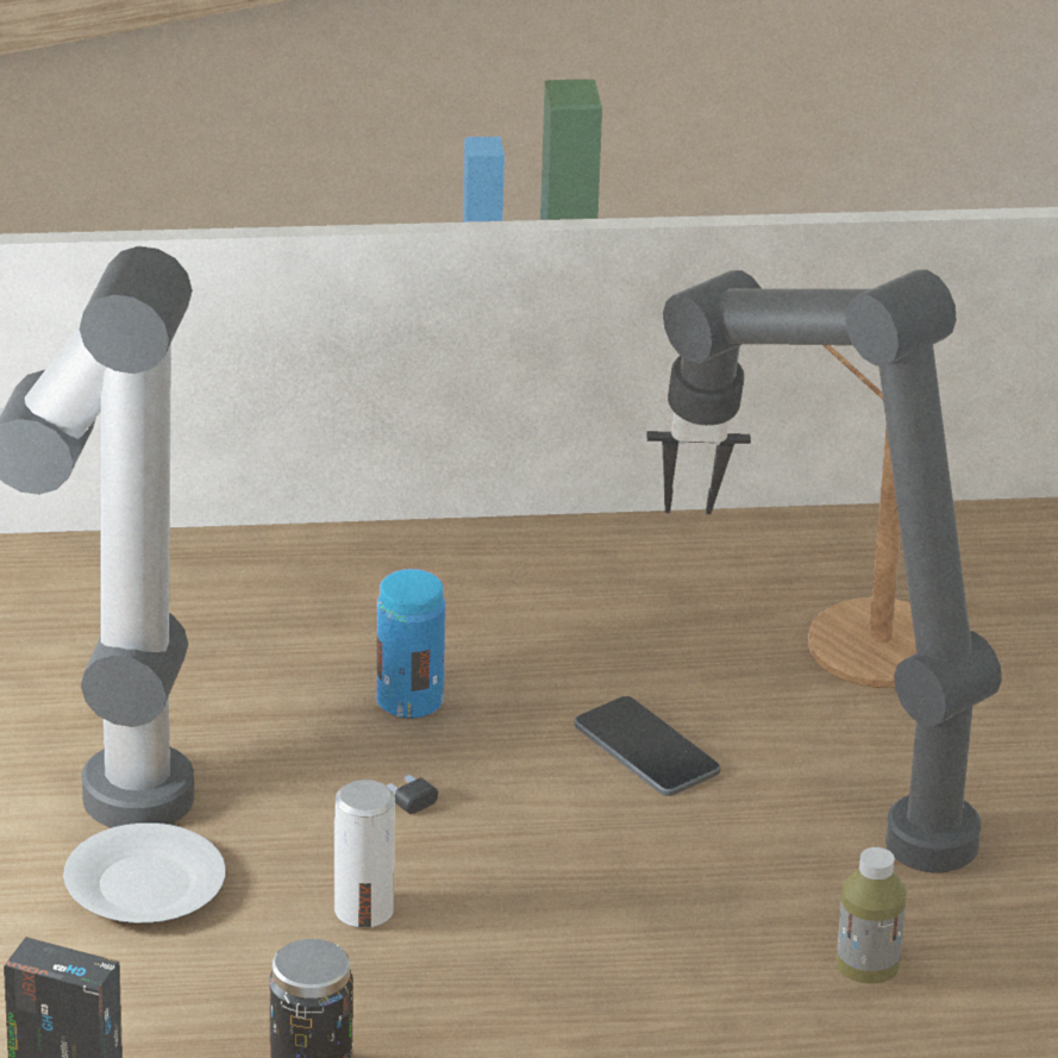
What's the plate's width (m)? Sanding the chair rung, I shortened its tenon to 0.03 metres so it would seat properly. 0.14
